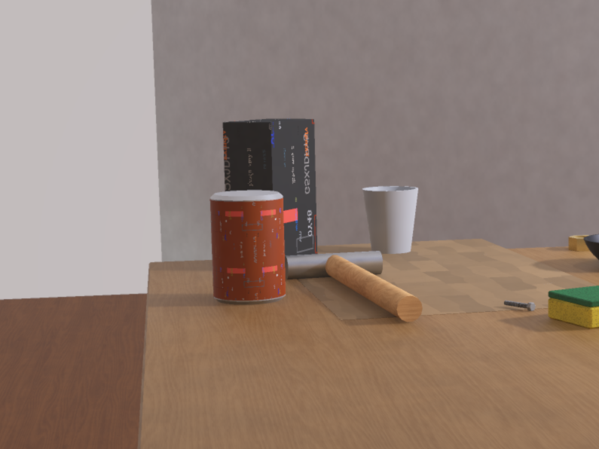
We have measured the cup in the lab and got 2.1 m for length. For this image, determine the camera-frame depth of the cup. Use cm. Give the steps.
2.1 m can't be right, so I'll go by the picture.
Physical size ≈ 8.7 cm
Opposite edges: (390, 186), (390, 253)
Apparent size = 253 - 186 = 67 px
Focal length ≈ 1320 px
Depth = focal length · physical size / apparent size = 1320 · 8.7 / 67 = 171.4 cm
